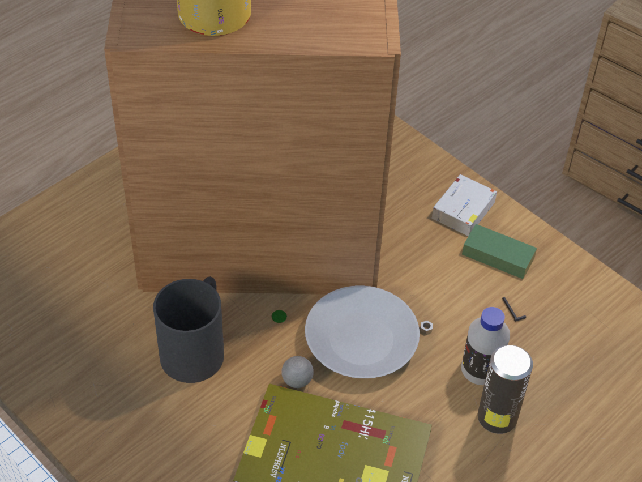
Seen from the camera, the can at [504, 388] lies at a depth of 150 centimeters.
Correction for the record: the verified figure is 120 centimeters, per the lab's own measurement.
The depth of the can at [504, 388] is 120 centimeters.
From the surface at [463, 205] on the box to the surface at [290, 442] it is 39 centimeters.
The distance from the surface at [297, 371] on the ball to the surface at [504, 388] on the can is 22 centimeters.
